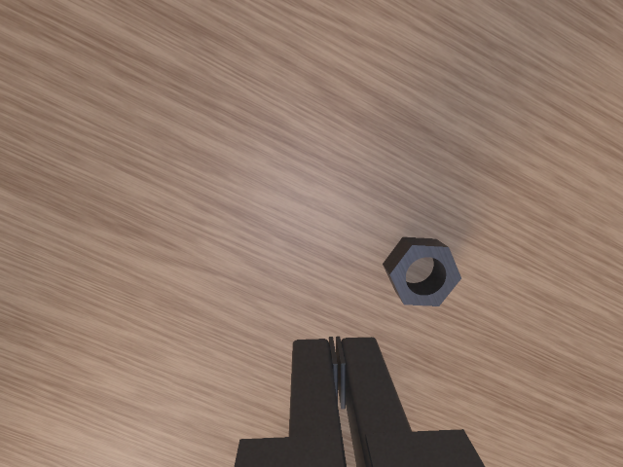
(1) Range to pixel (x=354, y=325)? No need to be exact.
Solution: 16 cm
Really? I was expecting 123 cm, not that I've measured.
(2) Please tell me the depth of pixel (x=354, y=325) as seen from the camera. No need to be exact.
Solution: 16 cm
